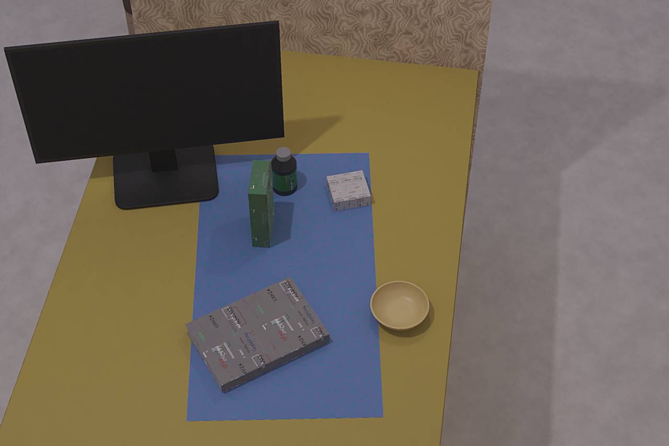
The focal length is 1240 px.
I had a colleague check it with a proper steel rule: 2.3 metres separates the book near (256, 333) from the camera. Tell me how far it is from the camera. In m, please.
2.3
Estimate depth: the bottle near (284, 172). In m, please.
2.49
